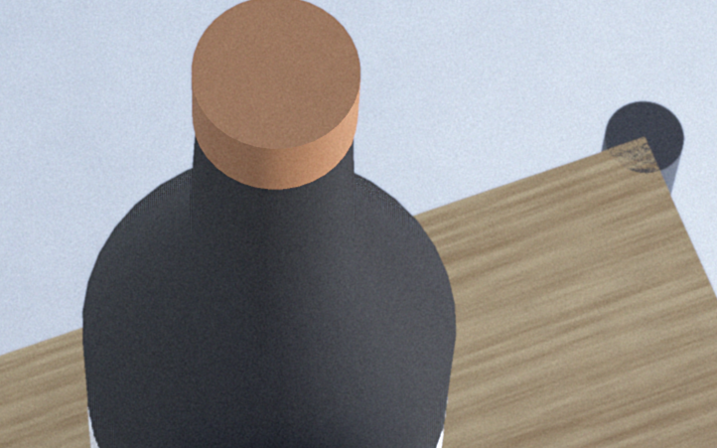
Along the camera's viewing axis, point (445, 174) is 1.512 meters out.
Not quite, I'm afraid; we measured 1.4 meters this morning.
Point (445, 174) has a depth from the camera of 1.4 meters.
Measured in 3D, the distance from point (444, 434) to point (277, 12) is 0.284 meters.
